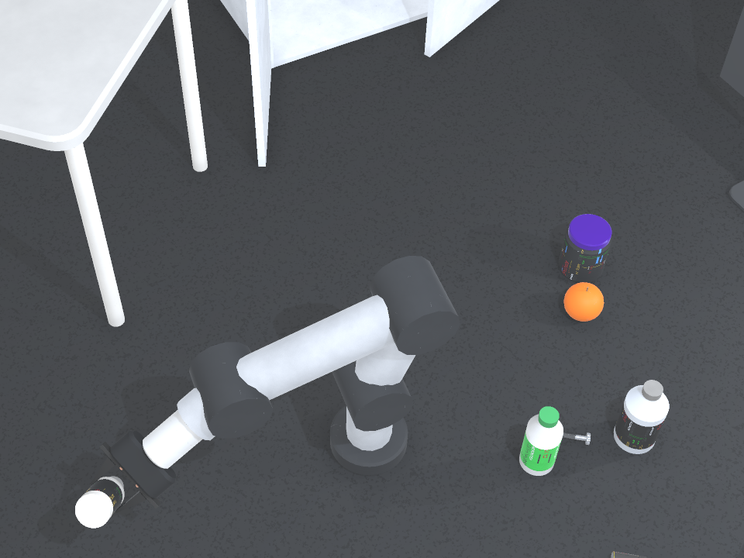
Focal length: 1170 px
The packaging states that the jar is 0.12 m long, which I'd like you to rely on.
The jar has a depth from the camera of 1.97 m.
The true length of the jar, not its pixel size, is 0.12 m.
